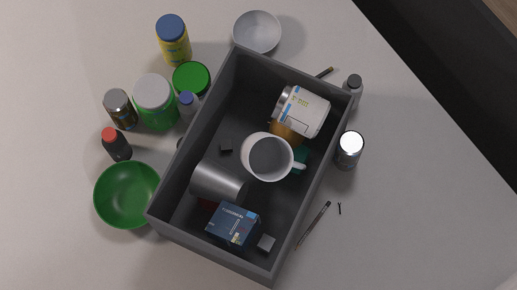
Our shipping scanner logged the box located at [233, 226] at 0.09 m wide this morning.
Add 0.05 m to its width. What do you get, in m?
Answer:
It works out to 0.14 m.
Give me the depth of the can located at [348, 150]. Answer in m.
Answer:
Measured from the camera, the can located at [348, 150] is 1.5 m away.
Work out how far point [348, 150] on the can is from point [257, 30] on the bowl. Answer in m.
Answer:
The vector from point [348, 150] on the can to point [257, 30] on the bowl has a length of 0.4 m.
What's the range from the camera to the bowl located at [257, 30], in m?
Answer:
The z-distance from the camera to the bowl located at [257, 30] is 1.74 m.
